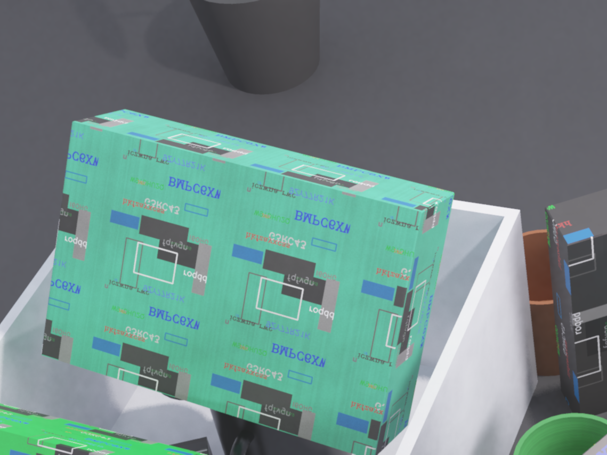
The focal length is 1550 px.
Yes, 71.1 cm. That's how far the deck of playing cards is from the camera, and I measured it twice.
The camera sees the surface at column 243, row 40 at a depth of 138.6 cm.
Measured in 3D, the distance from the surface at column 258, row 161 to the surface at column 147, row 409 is 31.8 cm.
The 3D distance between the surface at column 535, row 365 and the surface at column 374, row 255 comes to 27.8 cm.
